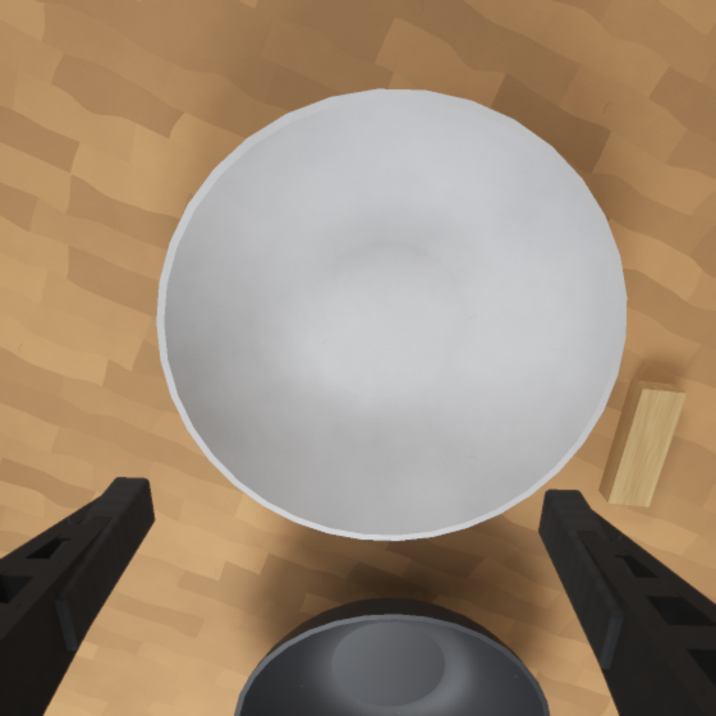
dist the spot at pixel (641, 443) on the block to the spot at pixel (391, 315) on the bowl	0.139m
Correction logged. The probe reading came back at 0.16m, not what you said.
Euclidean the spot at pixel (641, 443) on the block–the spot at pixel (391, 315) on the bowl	0.16m
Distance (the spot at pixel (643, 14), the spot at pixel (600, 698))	0.433m
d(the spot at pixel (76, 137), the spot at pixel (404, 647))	0.371m
